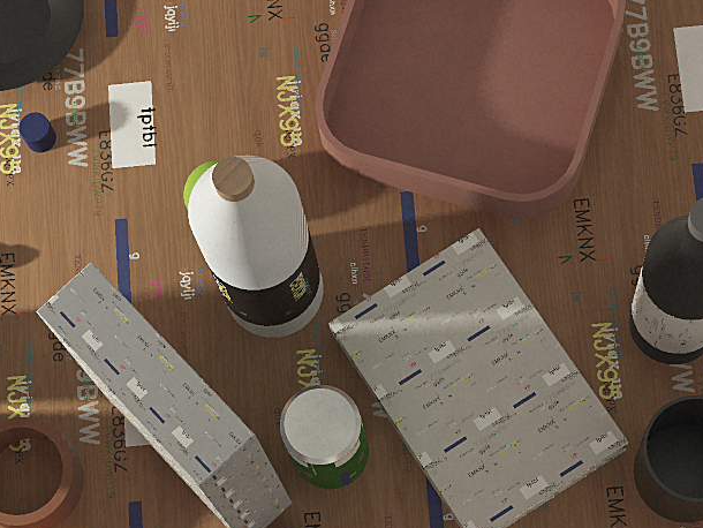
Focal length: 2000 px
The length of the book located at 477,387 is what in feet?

0.8

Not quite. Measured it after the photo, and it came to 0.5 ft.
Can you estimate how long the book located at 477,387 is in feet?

0.5

